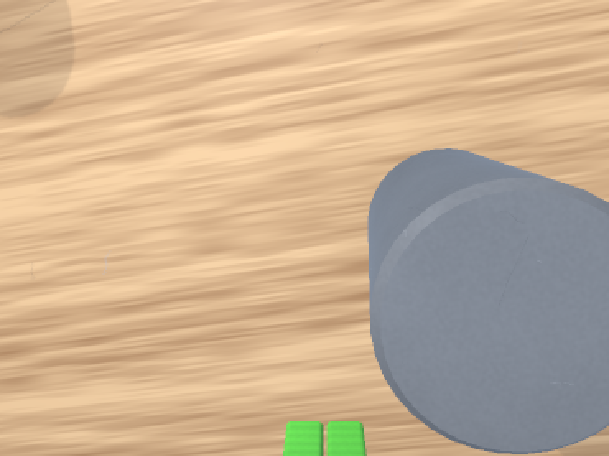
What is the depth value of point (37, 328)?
15.5 cm
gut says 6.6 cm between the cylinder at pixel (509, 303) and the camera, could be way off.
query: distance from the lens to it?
6.7 cm
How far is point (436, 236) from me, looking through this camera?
6.6 cm
